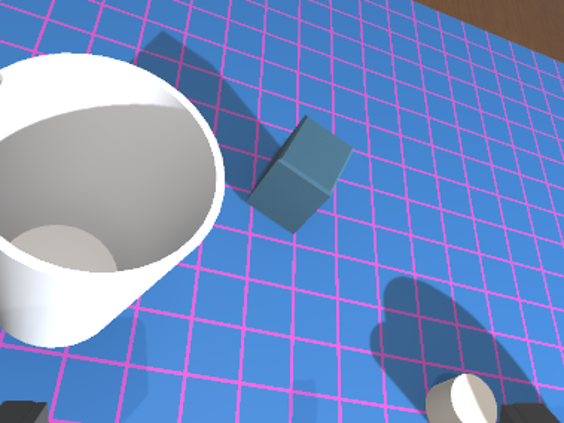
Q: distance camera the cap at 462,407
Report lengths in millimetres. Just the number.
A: 301
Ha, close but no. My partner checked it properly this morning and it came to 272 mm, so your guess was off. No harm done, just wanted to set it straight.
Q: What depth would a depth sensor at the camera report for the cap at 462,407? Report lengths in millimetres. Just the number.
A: 272
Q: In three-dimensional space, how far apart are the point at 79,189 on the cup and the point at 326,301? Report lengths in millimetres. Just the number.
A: 127
